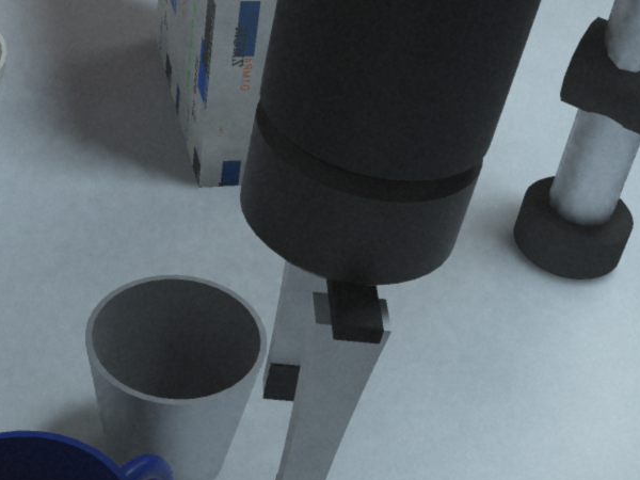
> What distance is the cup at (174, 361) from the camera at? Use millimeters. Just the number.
583
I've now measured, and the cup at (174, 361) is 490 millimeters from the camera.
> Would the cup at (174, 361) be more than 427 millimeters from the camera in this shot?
yep
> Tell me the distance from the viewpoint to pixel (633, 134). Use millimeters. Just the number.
567
